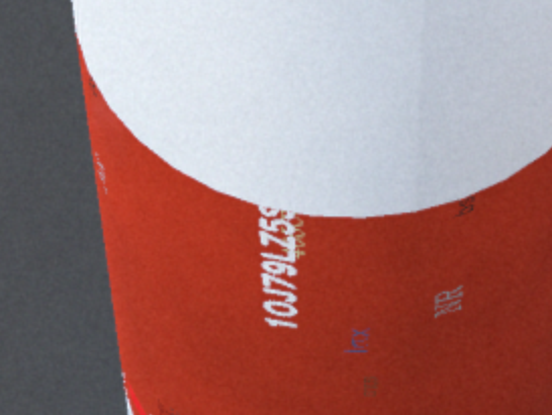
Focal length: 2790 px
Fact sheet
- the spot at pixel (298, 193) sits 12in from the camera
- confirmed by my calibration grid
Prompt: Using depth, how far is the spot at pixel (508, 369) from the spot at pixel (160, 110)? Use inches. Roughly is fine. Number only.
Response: 3

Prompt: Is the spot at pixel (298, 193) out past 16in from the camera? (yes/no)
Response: no

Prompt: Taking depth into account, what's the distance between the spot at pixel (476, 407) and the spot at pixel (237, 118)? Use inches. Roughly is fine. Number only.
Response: 3

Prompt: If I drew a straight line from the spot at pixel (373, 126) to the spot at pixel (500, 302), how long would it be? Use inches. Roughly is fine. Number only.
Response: 2

